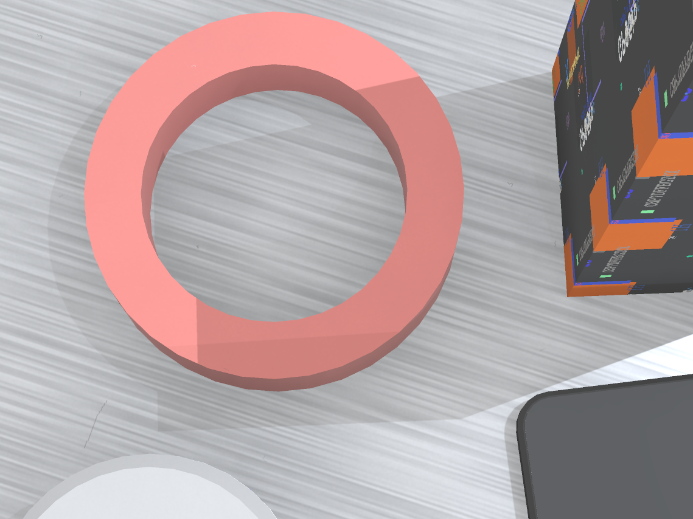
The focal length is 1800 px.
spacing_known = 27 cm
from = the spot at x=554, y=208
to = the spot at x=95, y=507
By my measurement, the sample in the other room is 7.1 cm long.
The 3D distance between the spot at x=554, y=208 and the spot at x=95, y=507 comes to 27 cm.
